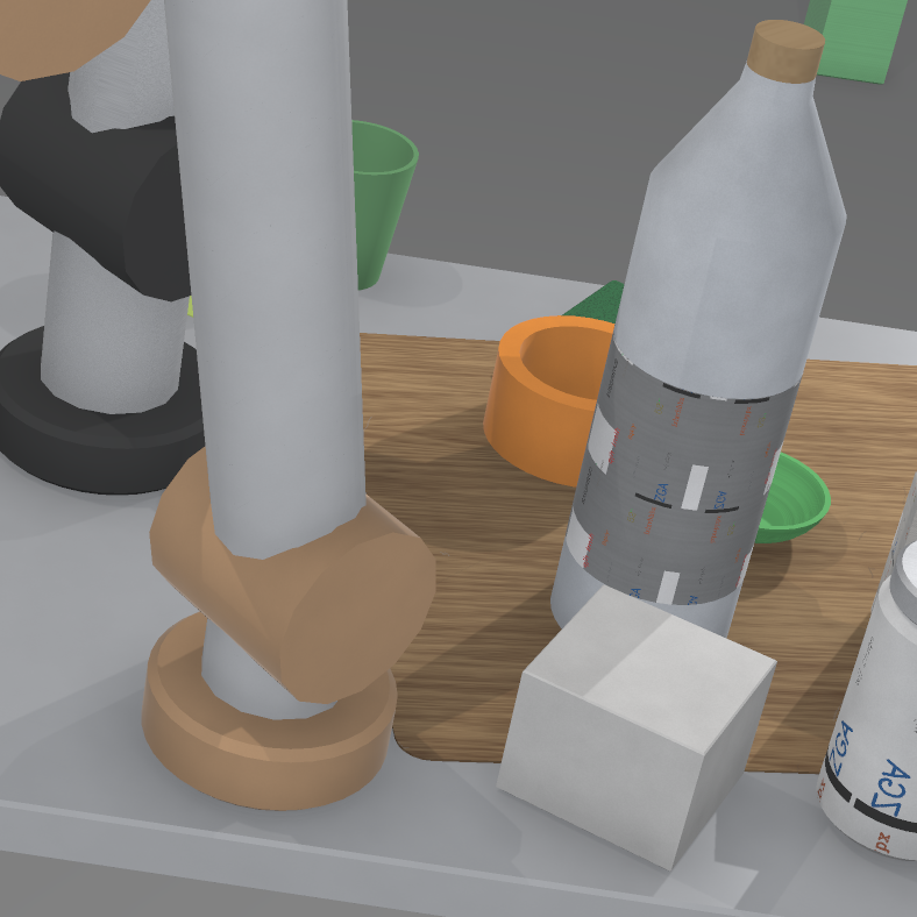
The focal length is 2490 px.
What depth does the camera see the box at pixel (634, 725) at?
1049 mm

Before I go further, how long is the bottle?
279 mm

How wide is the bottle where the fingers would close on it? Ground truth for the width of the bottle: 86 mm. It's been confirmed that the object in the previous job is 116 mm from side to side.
86 mm

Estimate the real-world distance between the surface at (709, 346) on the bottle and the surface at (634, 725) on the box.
173 mm

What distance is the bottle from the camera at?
1095 mm

